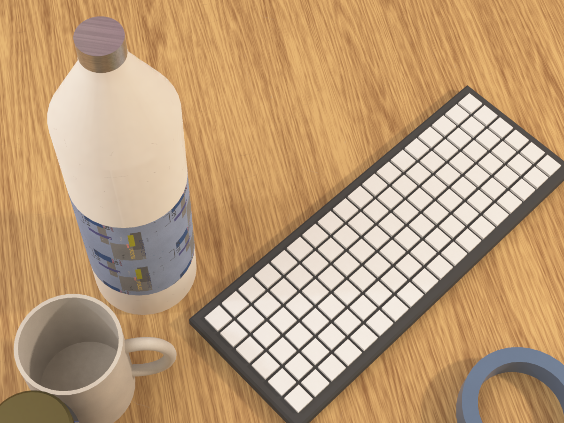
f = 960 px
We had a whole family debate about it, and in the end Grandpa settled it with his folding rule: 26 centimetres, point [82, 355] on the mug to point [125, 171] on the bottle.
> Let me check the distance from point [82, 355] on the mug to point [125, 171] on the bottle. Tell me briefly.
It comes to 26 centimetres.
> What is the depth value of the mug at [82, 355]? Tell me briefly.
It's 87 centimetres away.
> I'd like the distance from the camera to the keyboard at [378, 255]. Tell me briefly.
92 centimetres.
